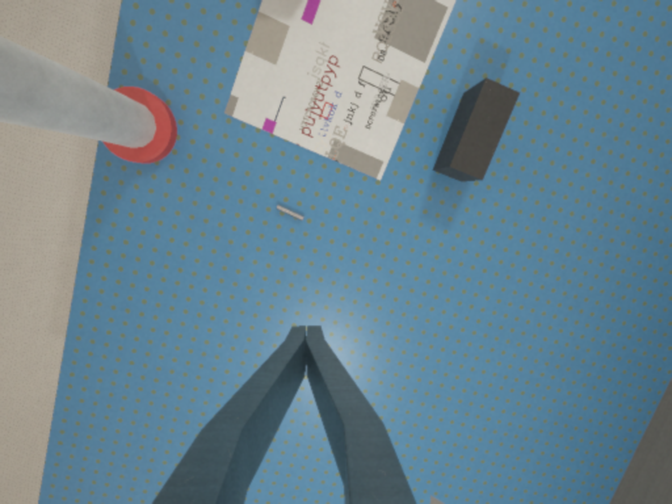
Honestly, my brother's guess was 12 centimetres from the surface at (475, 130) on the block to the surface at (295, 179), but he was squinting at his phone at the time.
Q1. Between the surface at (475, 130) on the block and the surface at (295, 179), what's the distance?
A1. 23.6 centimetres.

